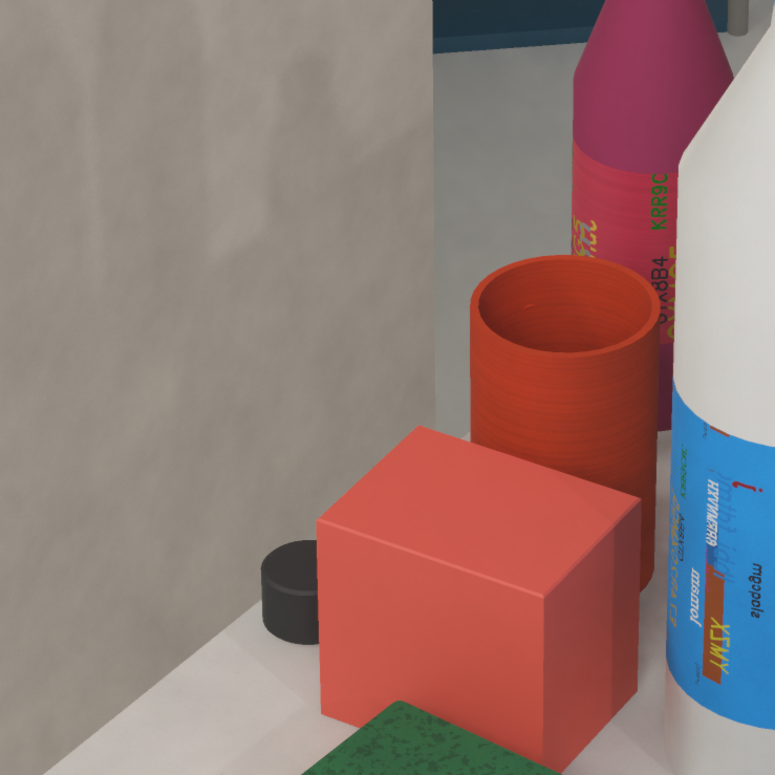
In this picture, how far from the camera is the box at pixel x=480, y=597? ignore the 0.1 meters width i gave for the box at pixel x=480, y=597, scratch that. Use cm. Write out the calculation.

Actual size ≈ 11.7 cm
Endpoints: (316, 559), (637, 633)
Size in pixels = √((637 - 316)² + (633 - 559)²) = 329 px
Focal length ≈ 4810 px
Depth = focal length × actual size / size in pixels = 4810 × 11.7 / 329 = 171.1 cm
